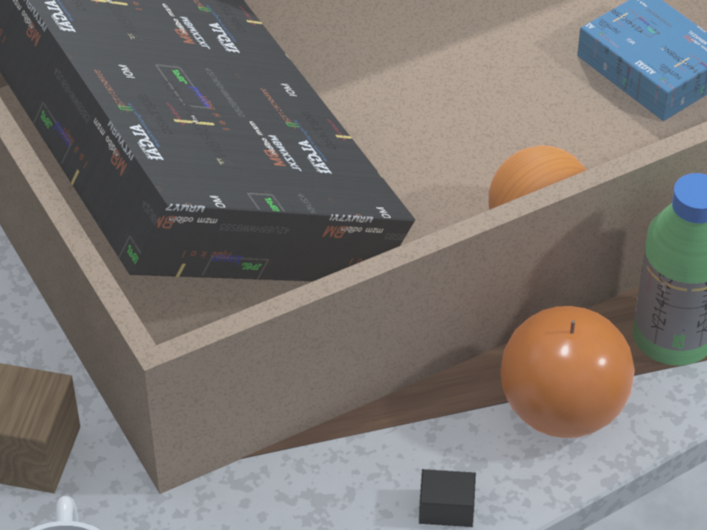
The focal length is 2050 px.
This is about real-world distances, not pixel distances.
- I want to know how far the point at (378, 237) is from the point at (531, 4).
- 1 ft
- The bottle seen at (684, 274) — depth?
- 4.1 ft
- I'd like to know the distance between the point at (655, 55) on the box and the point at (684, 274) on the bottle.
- 0.9 ft
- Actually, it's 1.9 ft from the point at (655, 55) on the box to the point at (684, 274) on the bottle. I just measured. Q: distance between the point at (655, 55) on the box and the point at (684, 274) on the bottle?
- 1.9 ft
